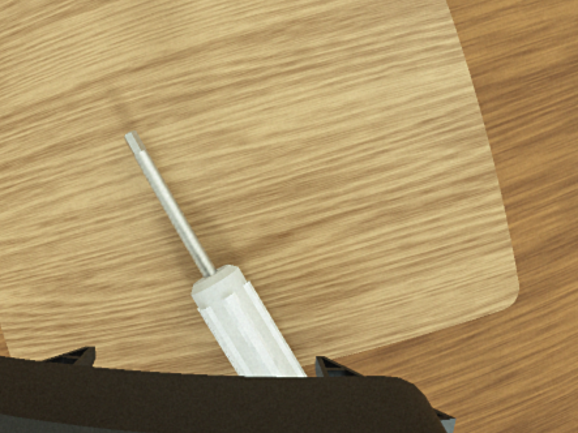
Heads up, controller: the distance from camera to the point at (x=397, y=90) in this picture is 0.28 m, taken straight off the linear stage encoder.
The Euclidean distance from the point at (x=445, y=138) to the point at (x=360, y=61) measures 0.063 m.
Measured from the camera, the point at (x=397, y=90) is 0.28 m away.
